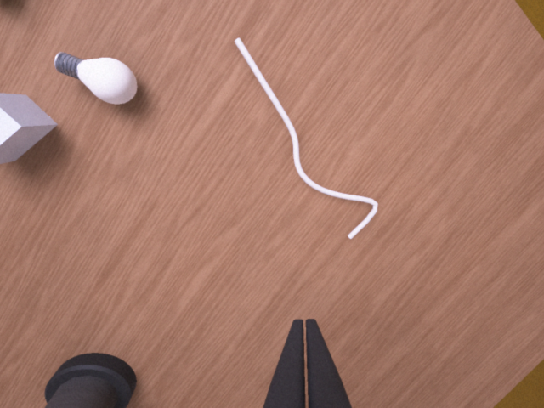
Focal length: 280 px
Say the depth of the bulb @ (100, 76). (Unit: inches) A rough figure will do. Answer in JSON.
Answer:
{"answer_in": 9}
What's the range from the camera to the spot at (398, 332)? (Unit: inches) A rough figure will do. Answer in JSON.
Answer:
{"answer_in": 15}
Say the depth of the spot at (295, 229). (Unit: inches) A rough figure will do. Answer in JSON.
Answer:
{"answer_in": 13}
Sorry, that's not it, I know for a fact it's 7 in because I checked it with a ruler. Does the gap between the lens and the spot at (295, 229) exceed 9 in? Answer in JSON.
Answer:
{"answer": false}
